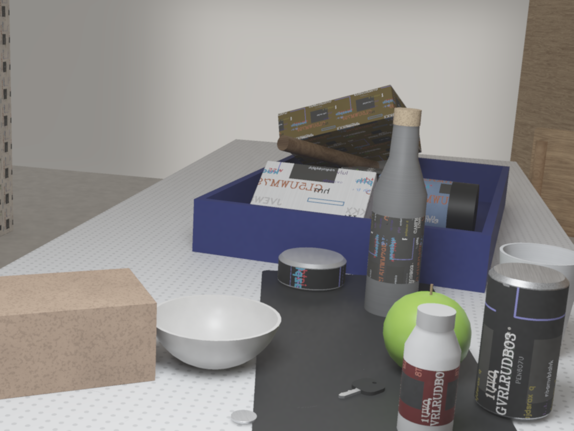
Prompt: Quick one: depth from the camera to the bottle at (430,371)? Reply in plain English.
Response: The camera is separated from the bottle at (430,371) by 631mm.

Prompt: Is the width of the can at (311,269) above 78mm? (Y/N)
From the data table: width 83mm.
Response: Y

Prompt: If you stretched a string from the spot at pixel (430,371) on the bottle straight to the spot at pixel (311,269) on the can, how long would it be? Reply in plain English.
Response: The distance from the spot at pixel (430,371) on the bottle to the spot at pixel (311,269) on the can is 365mm.

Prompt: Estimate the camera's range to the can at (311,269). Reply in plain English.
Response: The camera is separated from the can at (311,269) by 980mm.

